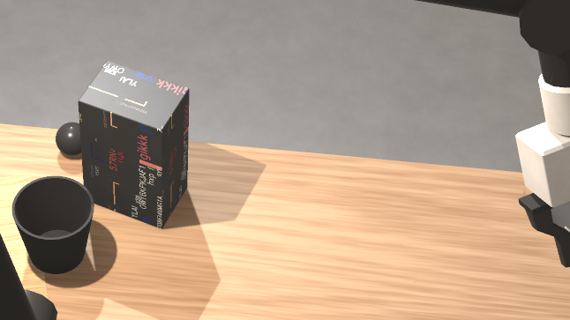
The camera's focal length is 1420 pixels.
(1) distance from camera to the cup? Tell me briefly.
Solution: The camera sees the cup at a depth of 5.2 ft.
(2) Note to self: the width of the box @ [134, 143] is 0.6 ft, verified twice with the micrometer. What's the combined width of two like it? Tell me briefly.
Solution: That comes to 1.2 ft.
